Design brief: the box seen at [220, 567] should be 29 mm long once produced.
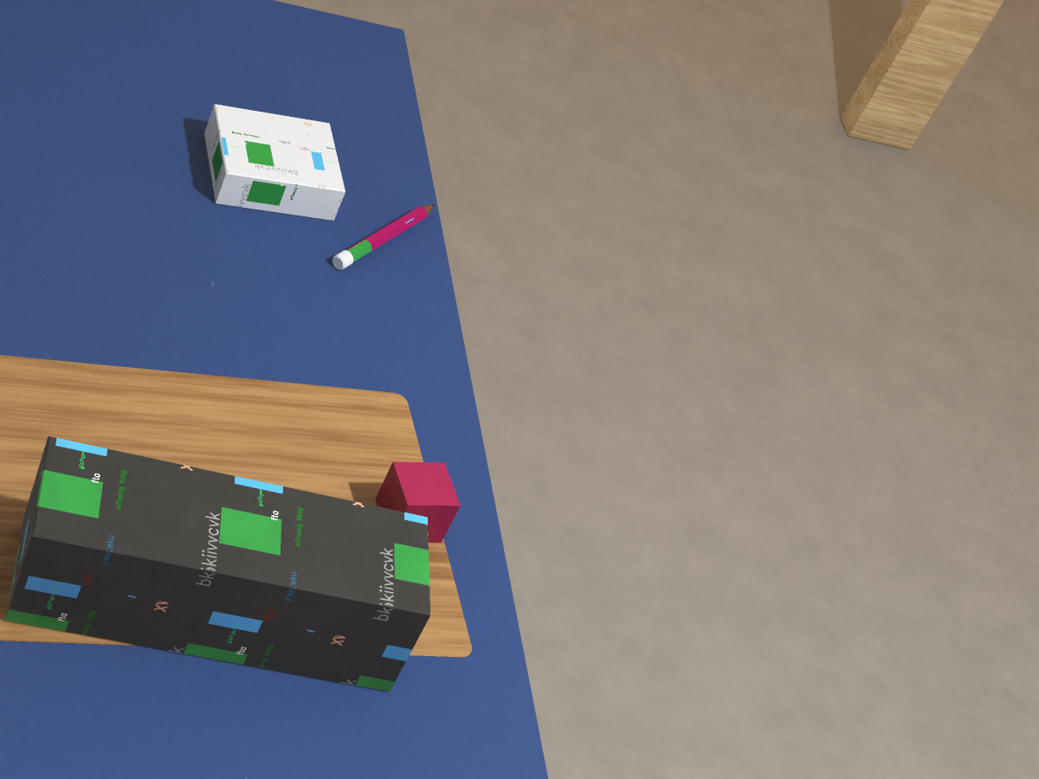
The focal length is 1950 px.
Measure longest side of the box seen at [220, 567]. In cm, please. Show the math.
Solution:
Depth: about 99.8 cm
Opposite edges: (22, 527), (430, 603)
Apparent size = sqrt((430 - 22)^2 + (603 - 527)^2) = 415 px
Real size = depth * apparent size / focal length = 99.8 * 415 / 1950 = 21.2 cm
